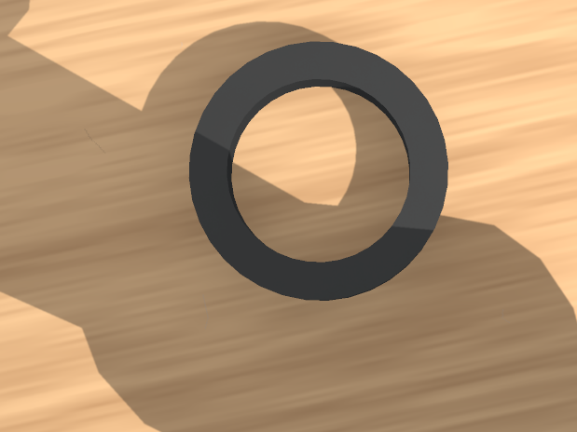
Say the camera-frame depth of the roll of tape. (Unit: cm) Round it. about 75 cm
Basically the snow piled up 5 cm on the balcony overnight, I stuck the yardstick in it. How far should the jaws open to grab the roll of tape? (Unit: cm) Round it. about 11 cm
